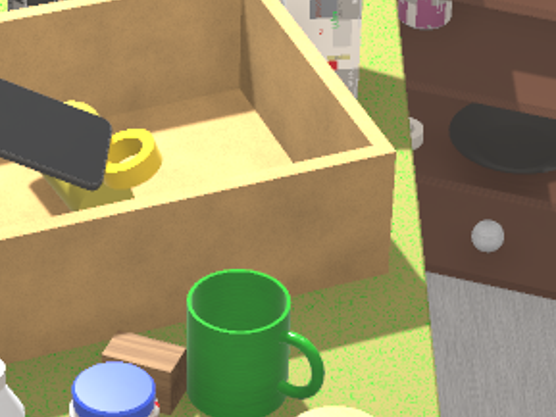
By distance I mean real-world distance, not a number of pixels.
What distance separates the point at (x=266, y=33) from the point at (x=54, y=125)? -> 0.24m
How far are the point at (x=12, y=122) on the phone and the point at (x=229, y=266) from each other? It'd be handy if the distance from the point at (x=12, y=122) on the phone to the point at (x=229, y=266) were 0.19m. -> 0.21m
